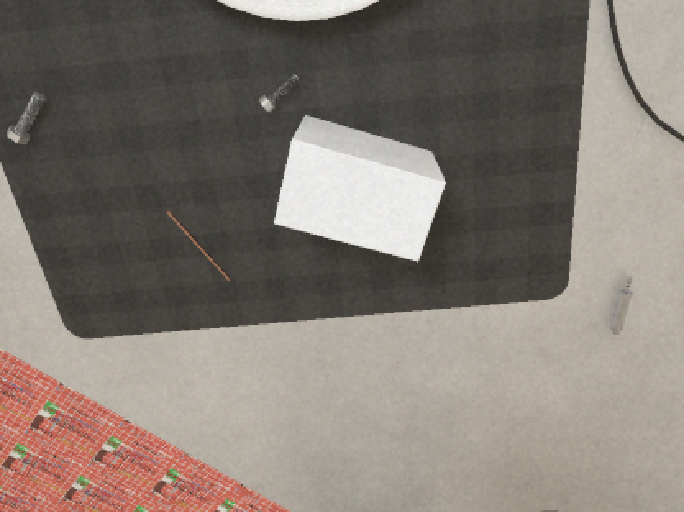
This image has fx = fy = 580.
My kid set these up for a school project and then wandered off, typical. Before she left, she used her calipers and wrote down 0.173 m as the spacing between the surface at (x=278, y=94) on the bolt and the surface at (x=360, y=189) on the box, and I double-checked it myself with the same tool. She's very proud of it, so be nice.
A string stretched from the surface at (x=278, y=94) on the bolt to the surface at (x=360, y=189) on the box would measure 0.173 m.
